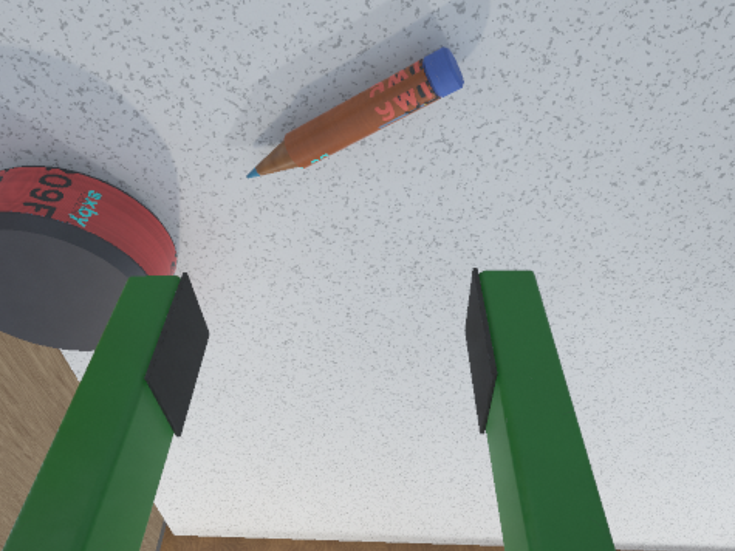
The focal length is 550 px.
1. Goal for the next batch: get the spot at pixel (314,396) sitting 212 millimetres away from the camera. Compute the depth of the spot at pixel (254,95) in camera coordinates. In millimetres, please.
About 190 millimetres.
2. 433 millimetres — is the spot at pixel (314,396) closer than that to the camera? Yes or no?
Yes.
